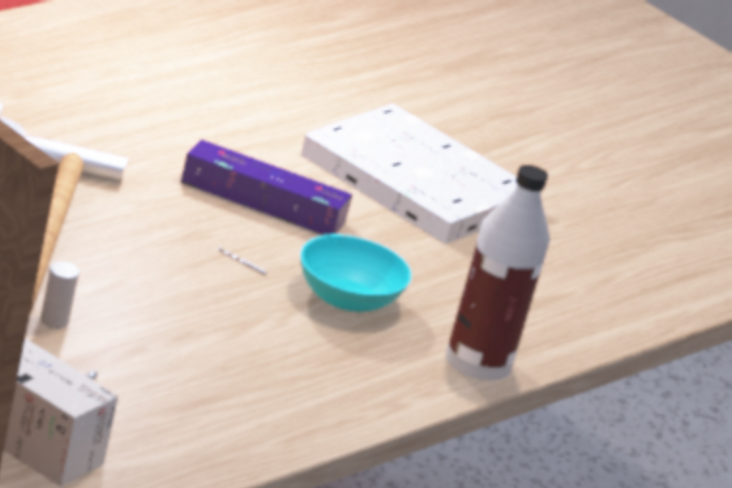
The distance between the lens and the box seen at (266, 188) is 3.32 m.
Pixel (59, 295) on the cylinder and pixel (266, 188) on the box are 0.37 m apart.
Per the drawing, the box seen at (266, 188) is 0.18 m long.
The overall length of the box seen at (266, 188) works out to 0.18 m.
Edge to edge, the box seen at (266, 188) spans 0.05 m.
